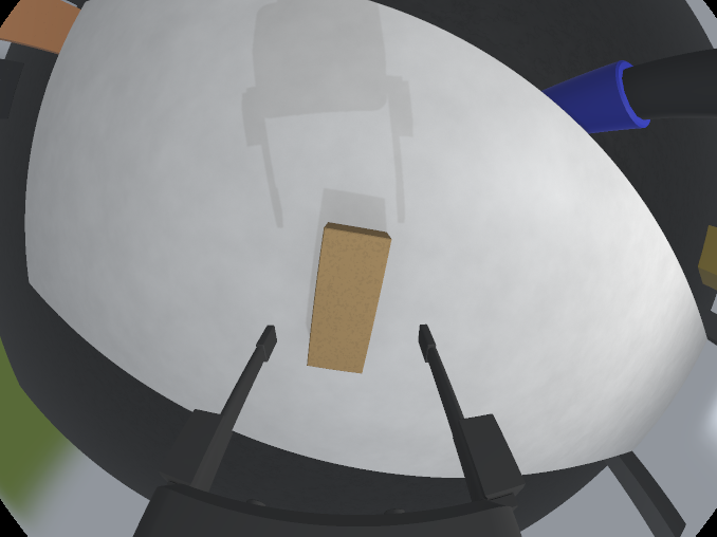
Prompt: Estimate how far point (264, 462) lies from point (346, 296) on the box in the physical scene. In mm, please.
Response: A string stretched from point (346, 296) on the box to point (264, 462) would measure 1723 mm.

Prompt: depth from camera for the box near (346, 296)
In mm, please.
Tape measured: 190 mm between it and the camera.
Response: The box near (346, 296) is at a depth of 190 mm.

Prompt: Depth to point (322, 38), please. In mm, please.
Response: Relative to the camera, point (322, 38) sits at a depth of 158 mm.

